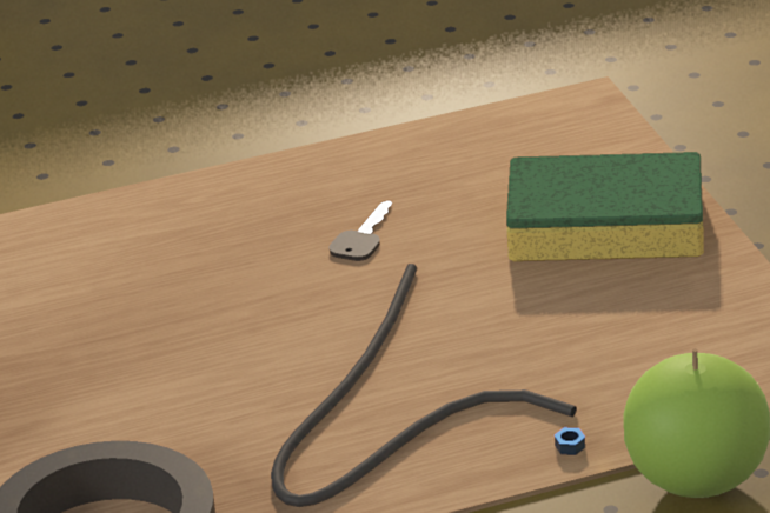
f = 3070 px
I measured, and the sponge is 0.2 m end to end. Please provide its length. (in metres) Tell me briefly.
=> Along its longest axis, the sponge measures 0.2m.
